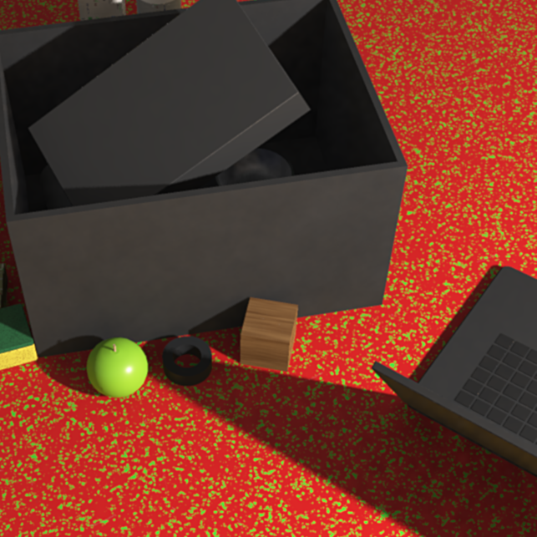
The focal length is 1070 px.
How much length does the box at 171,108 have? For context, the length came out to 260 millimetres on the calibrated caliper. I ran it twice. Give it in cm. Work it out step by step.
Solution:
True span ≈ 26.0 cm (as stated)
No estimate is needed, so the answer is 26.0 cm.
